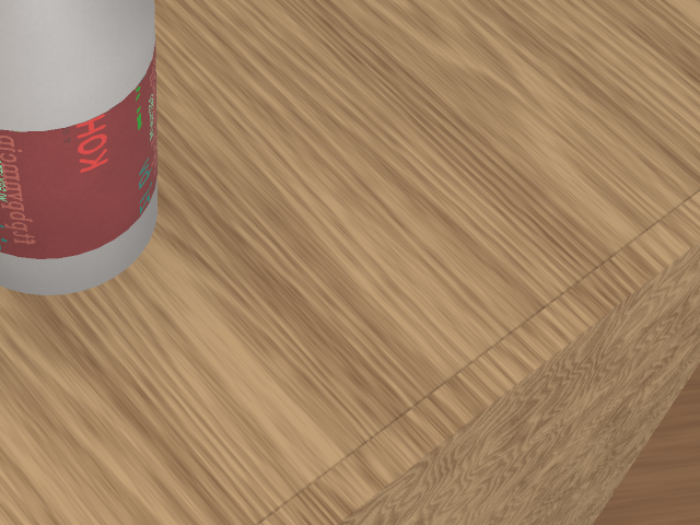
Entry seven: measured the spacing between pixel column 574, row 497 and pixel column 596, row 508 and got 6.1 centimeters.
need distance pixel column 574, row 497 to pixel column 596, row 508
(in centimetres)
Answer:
6.1 centimeters.
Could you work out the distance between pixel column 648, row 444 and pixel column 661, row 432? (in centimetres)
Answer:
Roughly 0.8 centimeters.
